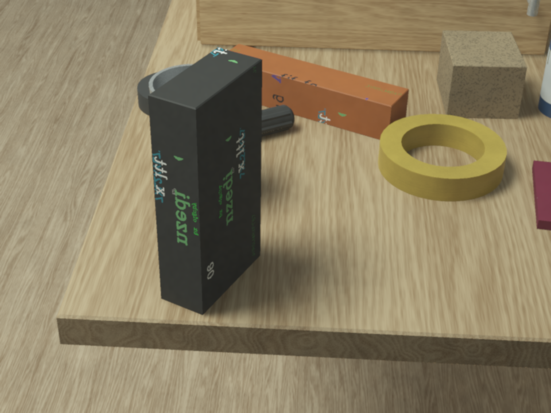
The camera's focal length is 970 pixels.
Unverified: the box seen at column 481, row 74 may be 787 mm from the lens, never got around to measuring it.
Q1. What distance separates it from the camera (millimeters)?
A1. 951 mm

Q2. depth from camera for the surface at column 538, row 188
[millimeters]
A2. 858 mm

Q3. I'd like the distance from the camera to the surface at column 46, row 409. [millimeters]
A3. 1552 mm

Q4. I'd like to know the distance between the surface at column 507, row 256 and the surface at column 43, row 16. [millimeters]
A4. 2268 mm

